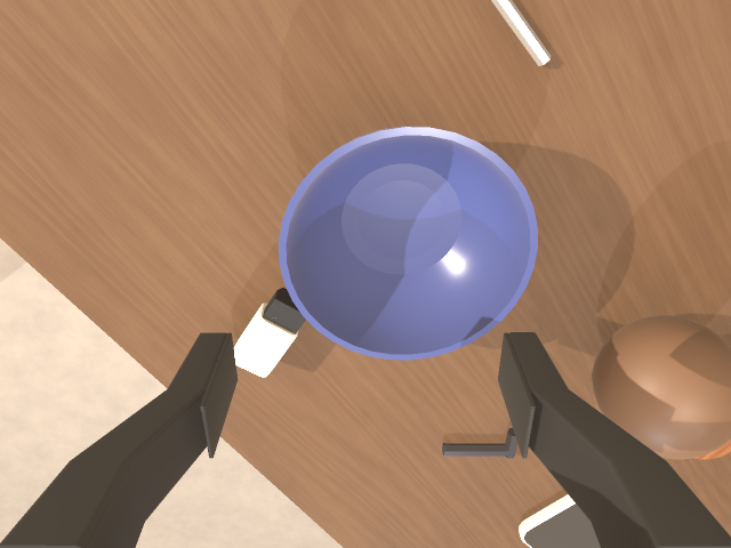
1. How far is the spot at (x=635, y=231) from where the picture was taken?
0.272m
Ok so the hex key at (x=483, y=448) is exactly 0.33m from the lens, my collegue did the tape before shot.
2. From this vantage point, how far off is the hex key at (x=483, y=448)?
0.33m
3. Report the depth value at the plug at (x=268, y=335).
0.274m
